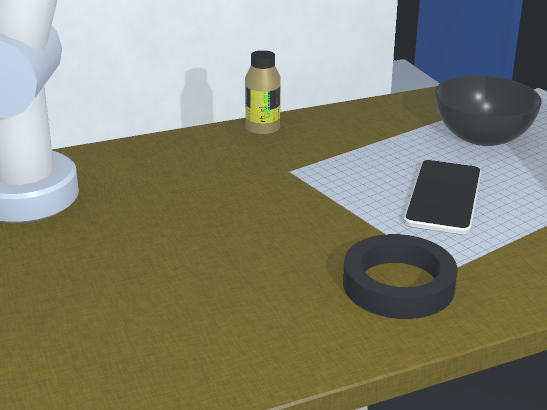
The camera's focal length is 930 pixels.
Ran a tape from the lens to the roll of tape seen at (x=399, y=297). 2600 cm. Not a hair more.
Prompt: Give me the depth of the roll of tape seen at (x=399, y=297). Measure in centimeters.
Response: 2600 cm can't be right. It looks like about 84.1 cm.

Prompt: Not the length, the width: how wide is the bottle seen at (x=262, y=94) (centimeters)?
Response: 4.4 cm

